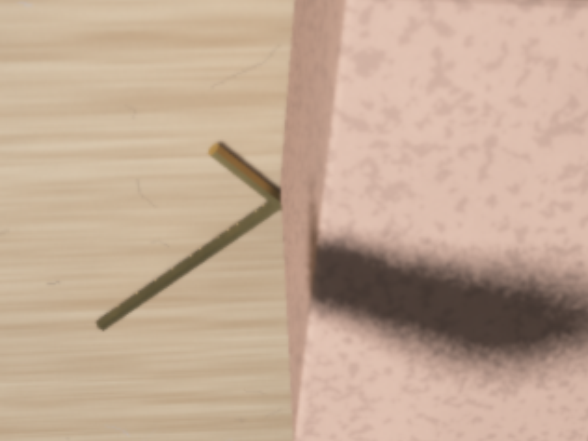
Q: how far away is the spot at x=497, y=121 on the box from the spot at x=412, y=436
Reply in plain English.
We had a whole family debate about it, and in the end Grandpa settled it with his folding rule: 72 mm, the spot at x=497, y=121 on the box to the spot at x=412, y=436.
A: The Euclidean distance from the spot at x=497, y=121 on the box to the spot at x=412, y=436 measures 72 mm.
